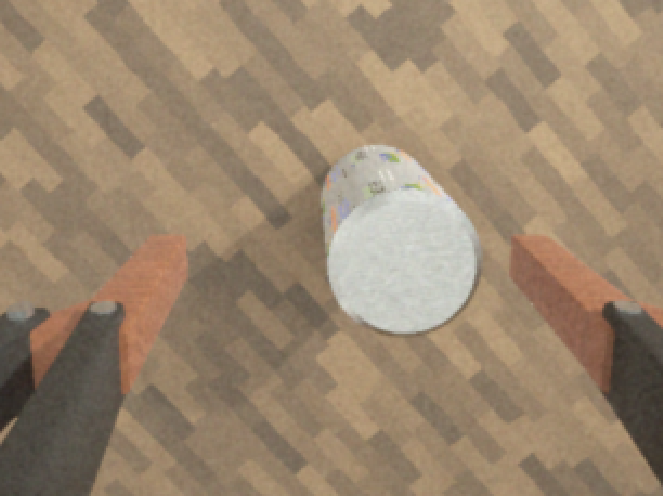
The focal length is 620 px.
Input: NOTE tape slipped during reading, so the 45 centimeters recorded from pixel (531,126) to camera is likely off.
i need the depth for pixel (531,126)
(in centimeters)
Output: roughly 37 centimetres
